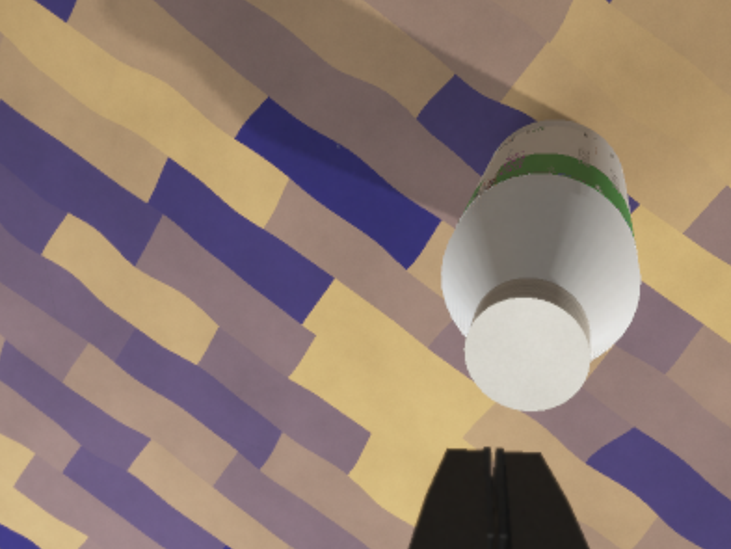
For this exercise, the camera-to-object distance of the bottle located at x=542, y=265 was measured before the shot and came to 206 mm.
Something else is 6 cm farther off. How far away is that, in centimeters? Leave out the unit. 26.6
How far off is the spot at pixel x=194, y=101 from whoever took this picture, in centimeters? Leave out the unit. 36.4
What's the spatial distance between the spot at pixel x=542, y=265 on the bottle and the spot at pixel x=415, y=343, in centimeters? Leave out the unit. 17.7
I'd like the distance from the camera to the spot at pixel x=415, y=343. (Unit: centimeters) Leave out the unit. 37.9
